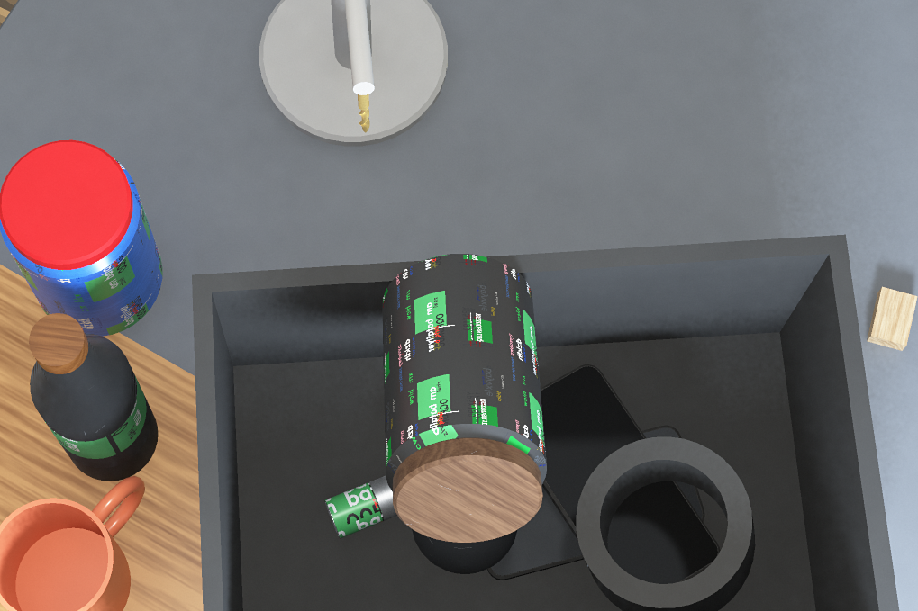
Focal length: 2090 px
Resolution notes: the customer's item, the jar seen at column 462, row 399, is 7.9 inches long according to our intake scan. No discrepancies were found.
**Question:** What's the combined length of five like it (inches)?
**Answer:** It works out to 39.5 inches.

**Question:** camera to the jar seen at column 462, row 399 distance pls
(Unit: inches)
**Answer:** The depth is 54.6 inches.

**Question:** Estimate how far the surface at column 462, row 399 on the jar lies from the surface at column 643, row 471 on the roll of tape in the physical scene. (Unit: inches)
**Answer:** I get 10.4 inches.

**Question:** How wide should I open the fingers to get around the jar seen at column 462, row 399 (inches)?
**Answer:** 4.2 inches wide.

